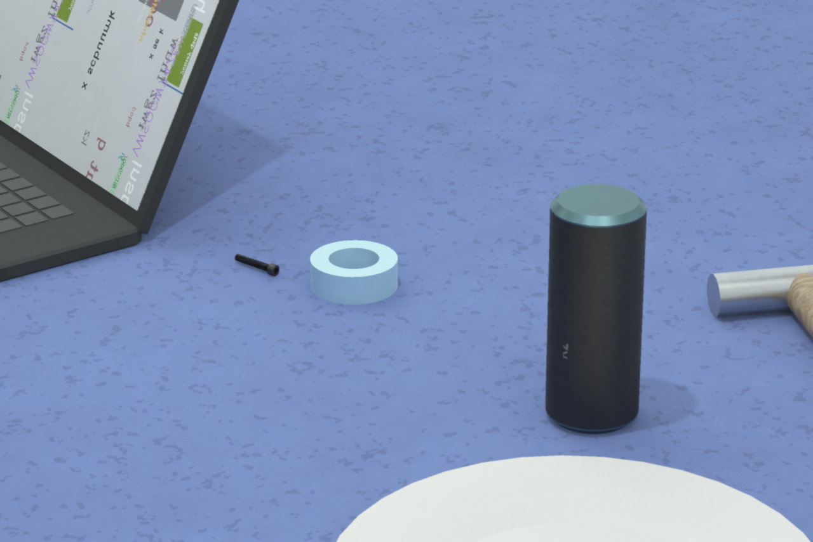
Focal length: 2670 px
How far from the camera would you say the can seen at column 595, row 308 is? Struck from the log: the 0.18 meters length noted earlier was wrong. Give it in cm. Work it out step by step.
Actual span ≈ 14.1 cm
Opposite edges: (589, 433), (599, 183)
Span in pixels = √((599 - 589)² + (433 - 183)²) = 250 px
Depth = focal length · actual span / span in pixels = 2670 · 14.1 / 250 = 150.6 cm
